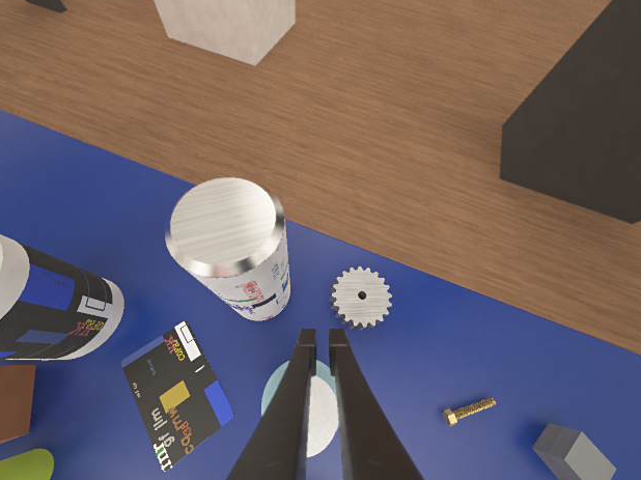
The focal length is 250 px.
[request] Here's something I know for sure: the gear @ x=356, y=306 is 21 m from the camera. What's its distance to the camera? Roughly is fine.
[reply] 21 m can't be right. It looks like about 21 cm.
